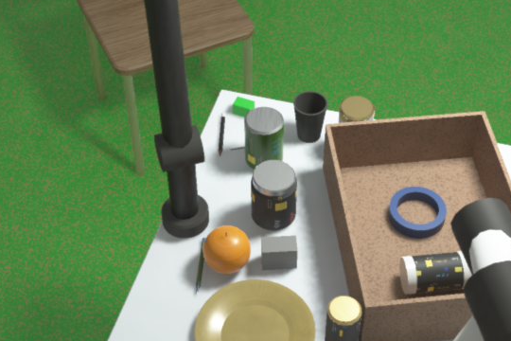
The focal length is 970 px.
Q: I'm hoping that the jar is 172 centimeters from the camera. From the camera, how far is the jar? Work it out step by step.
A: Physical size ~ 12.6 cm
Endpoints: (273, 160), (273, 229)
Size in the image = 229 - 160 = 69 px
Distance = focal length * physical size / size in the image = 970 * 12.6 / 69 = 177.1 cm
